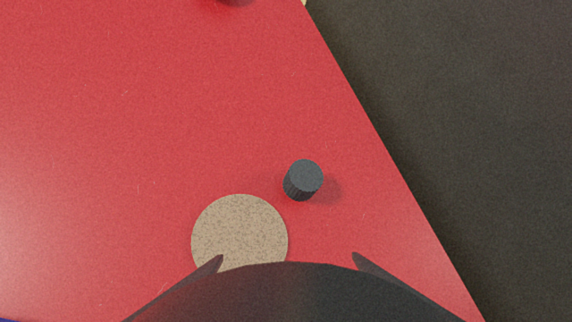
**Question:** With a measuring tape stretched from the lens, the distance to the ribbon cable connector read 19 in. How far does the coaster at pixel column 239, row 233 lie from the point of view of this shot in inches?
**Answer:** 11.5 in

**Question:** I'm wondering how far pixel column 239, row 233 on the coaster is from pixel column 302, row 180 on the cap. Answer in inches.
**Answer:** 3.3 in

